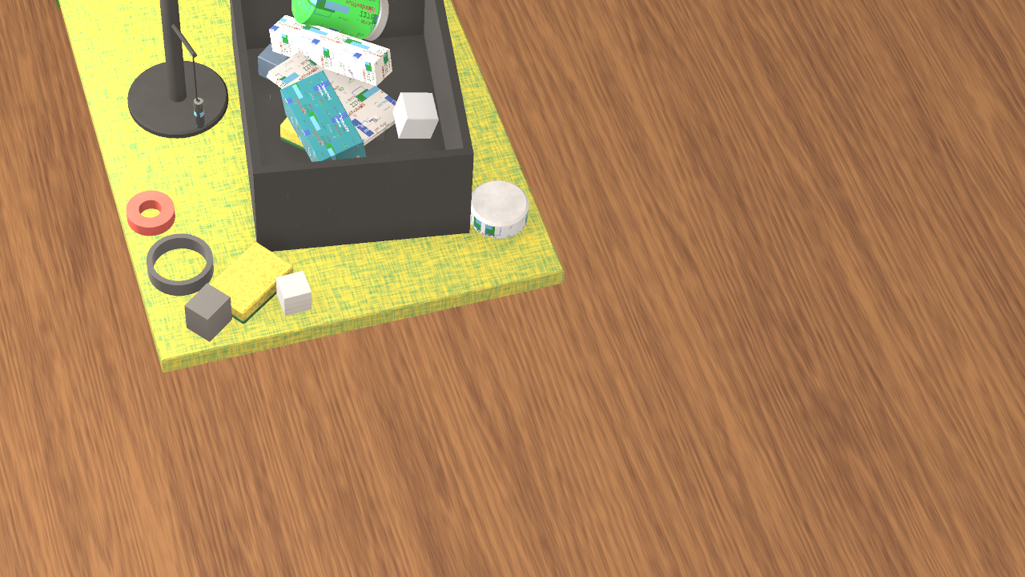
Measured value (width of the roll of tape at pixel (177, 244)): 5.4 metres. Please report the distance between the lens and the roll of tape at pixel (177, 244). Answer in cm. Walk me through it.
5.4 metres can't be right, so I'll go by the picture.
Actual size ≈ 9.6 cm
Opposite edges: (146, 264), (213, 264)
Size in the image = 213 − 146 = 67 px
Focal length ≈ 2360 px
Distance from the camera = focal length × actual size / size in the image = 2360 × 9.6 / 67 = 338.1 cm
